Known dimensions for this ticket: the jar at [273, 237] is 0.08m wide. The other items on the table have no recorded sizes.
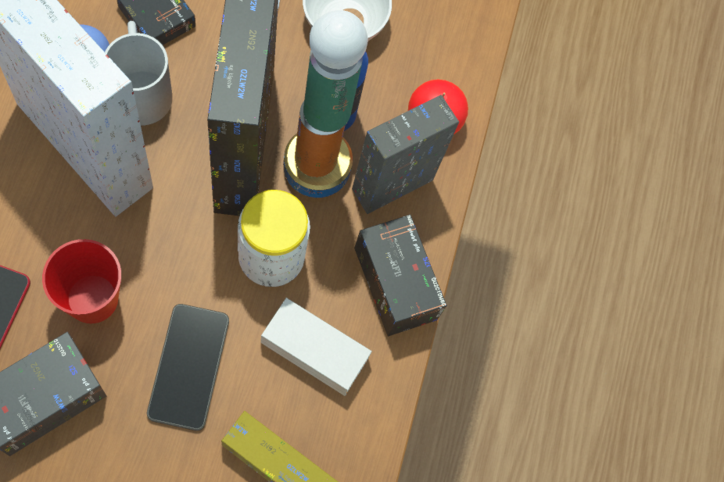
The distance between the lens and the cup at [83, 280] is 1.37m.
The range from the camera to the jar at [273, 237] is 1.26m.
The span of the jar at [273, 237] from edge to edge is 0.08m.
